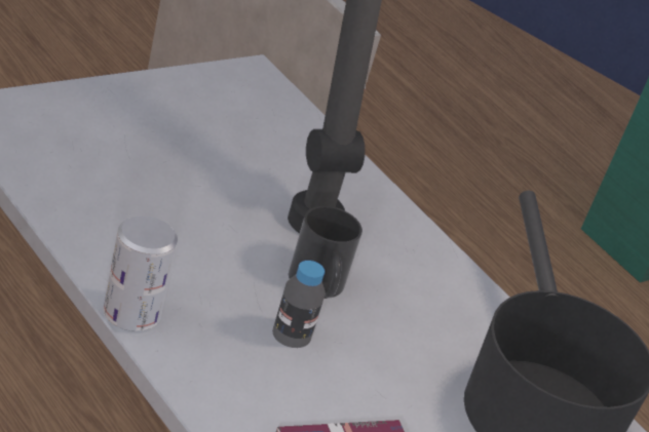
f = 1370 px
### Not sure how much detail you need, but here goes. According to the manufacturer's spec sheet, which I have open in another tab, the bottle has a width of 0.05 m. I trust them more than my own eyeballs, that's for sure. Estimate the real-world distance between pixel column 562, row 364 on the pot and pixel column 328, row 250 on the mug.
0.35 m

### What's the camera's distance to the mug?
1.78 m

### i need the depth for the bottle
1.7 m

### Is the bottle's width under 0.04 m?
No

